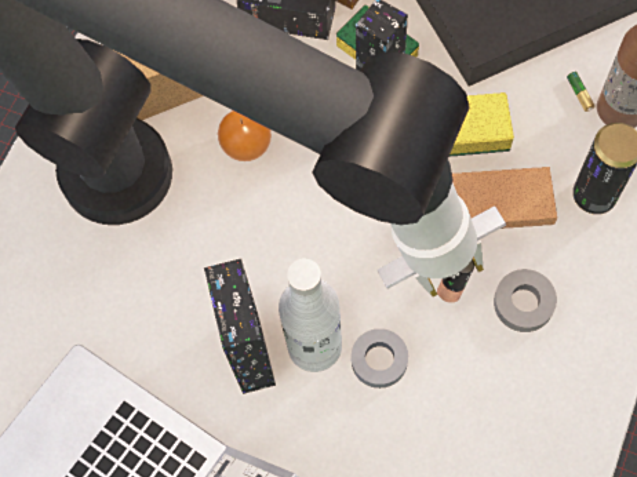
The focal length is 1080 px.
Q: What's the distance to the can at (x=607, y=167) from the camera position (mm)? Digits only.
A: 1132
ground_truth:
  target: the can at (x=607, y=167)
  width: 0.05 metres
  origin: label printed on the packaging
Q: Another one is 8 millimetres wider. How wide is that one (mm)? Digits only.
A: 58
